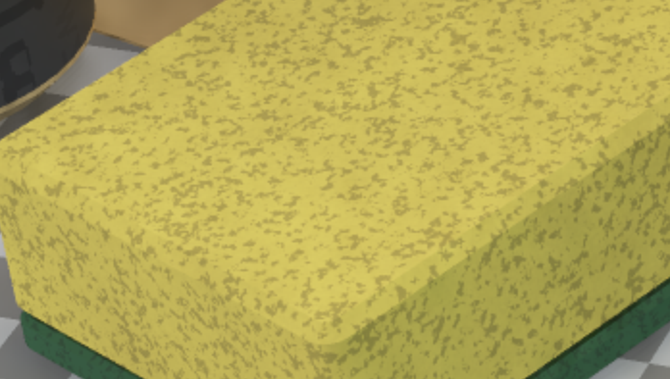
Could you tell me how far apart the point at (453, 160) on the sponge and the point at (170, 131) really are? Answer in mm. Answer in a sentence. The straight-line distance between the point at (453, 160) on the sponge and the point at (170, 131) is 41 millimetres.
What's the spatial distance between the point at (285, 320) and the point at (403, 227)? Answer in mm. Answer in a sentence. Taking depth into account, the point at (285, 320) and the point at (403, 227) are 22 millimetres apart.
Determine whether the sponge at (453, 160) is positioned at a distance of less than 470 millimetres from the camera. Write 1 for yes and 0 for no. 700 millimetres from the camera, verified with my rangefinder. 0
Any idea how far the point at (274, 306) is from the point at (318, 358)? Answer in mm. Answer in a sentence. Taking depth into account, the point at (274, 306) and the point at (318, 358) are 10 millimetres apart.
